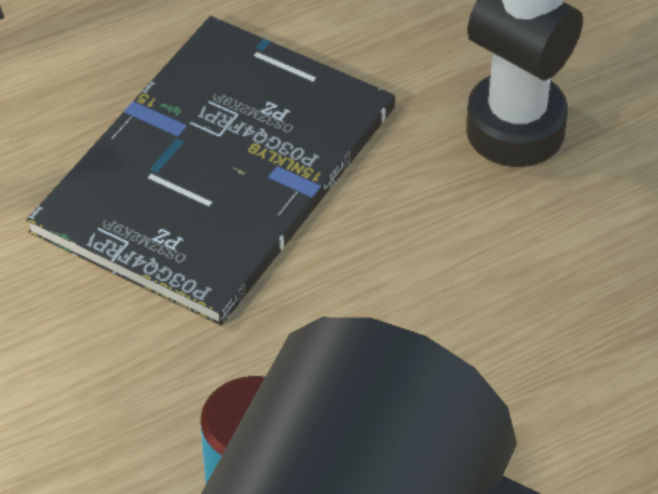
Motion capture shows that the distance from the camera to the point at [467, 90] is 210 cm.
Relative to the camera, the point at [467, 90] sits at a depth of 210 cm.
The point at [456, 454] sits 92.7 cm from the camera.
